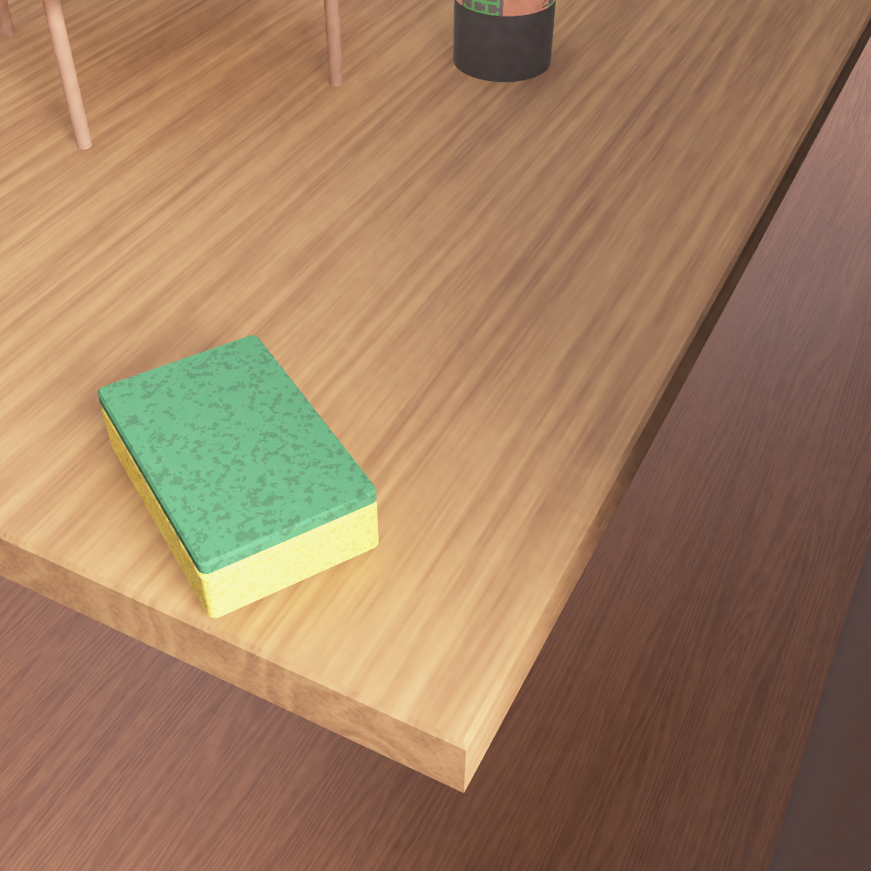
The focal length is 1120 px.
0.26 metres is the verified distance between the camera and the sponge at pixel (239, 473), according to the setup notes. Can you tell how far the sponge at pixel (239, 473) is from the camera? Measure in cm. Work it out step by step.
Distance from the camera = 26.0 cm, as given
No estimate is needed, so the answer is 26.0 cm.
